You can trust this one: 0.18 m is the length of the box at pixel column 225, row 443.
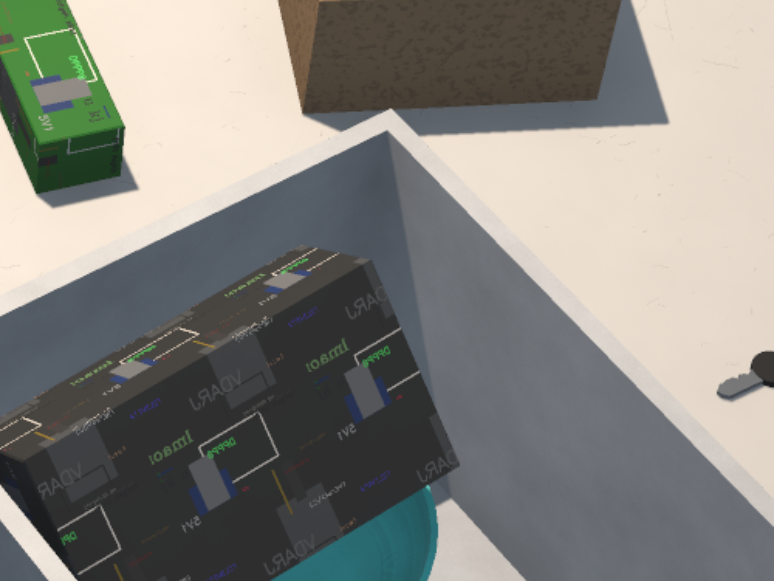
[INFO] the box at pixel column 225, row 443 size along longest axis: 0.18 m
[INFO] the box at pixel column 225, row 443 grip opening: 0.12 m
